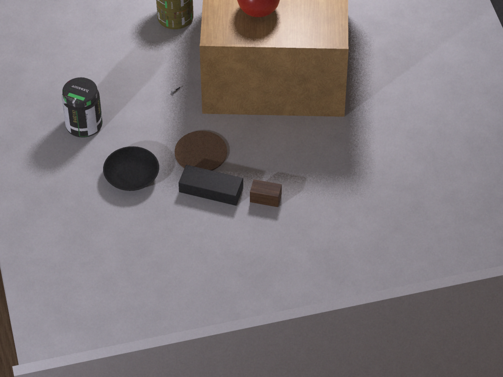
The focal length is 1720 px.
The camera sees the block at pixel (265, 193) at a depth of 326 cm.
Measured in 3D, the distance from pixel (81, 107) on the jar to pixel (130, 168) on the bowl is 15 cm.
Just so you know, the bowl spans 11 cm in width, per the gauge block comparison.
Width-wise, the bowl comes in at 11 cm.
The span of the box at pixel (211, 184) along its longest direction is 12 cm.
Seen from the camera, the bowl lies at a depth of 342 cm.
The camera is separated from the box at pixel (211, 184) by 336 cm.
